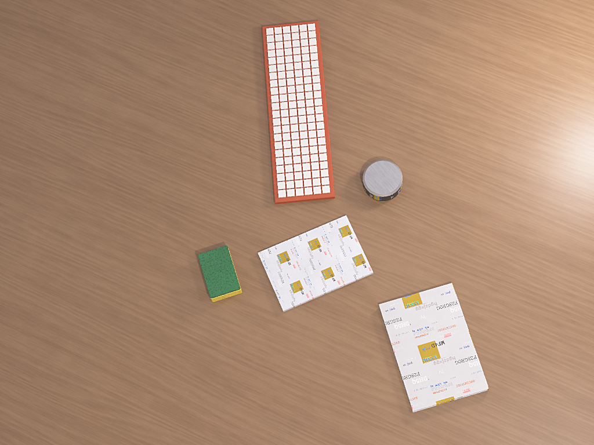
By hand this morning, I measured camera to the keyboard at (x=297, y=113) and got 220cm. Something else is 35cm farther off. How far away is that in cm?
255
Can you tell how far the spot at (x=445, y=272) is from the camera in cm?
208
